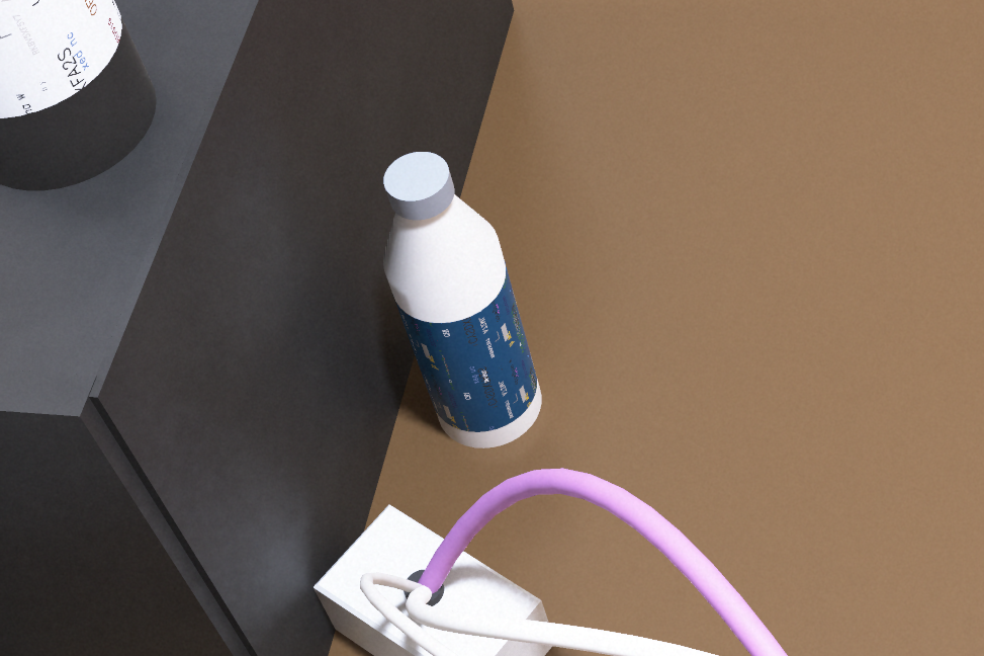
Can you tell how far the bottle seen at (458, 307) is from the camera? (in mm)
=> 854
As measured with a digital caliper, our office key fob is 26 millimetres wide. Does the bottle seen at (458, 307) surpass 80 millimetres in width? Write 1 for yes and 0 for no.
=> 0
